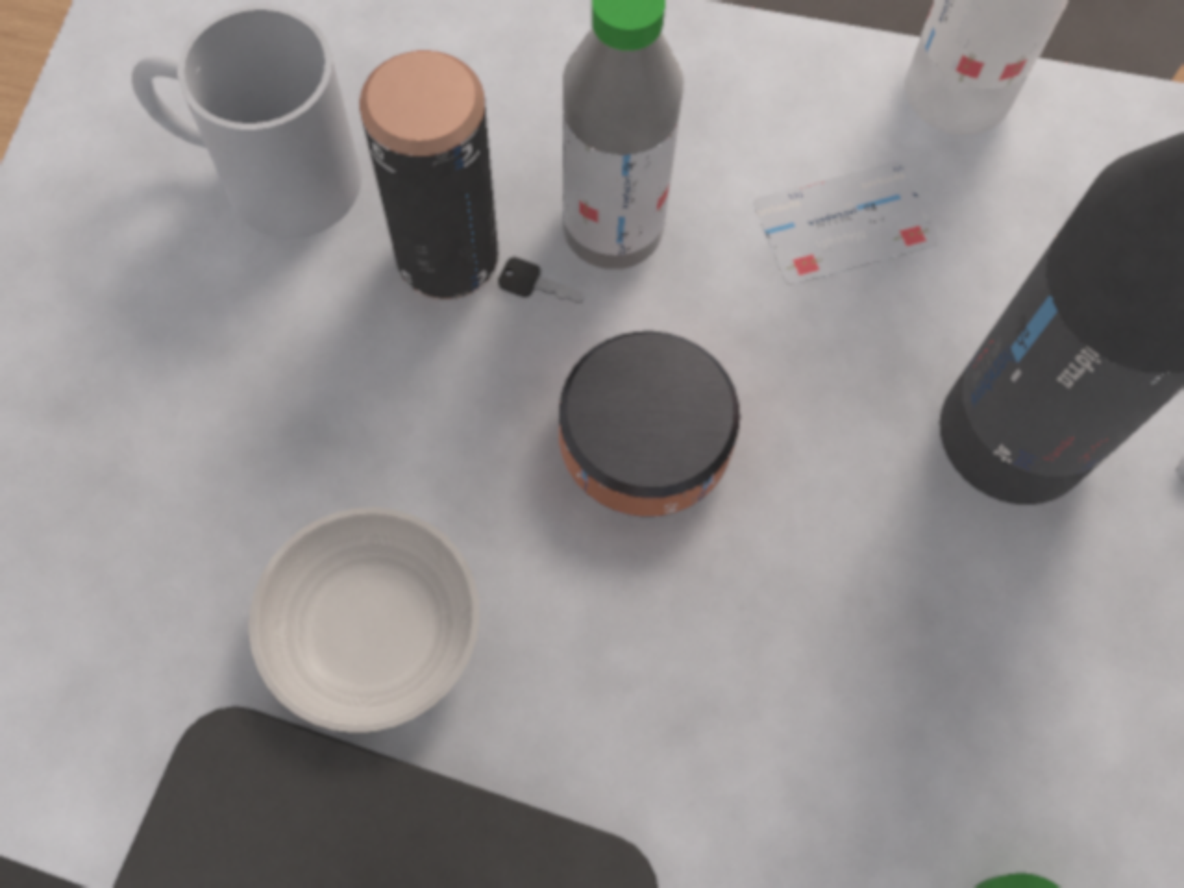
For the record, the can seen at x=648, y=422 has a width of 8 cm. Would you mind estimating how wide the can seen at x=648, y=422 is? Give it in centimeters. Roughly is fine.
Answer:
8 cm
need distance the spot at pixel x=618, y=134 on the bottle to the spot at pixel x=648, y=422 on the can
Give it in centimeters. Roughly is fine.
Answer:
13 cm
